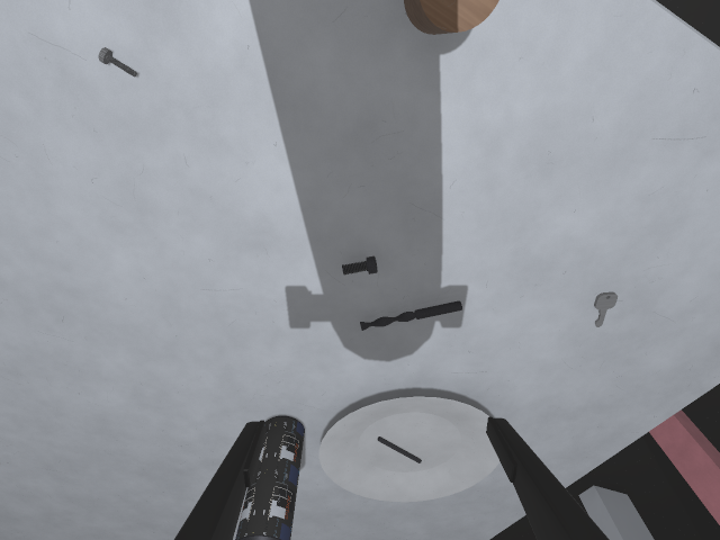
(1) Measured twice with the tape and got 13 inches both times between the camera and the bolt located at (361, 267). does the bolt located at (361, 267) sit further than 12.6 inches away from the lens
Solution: yes
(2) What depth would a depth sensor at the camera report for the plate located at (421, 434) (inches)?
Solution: around 19 inches
